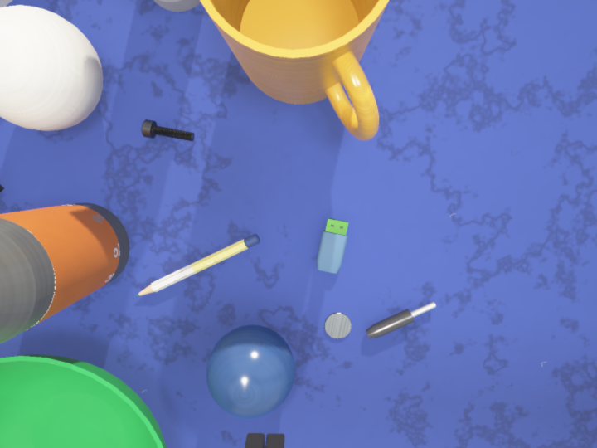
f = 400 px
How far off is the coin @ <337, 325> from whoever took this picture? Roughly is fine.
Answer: 28 centimeters.
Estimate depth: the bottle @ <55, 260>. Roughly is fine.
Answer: 20 centimeters.
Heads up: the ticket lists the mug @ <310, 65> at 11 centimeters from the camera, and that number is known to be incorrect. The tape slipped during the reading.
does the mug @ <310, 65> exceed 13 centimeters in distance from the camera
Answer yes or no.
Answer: Yes.
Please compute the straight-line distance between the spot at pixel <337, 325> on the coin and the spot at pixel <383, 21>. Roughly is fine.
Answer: 20 centimeters.
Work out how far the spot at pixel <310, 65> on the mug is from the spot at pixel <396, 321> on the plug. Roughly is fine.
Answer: 18 centimeters.
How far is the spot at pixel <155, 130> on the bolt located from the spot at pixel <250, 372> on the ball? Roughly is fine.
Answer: 16 centimeters.
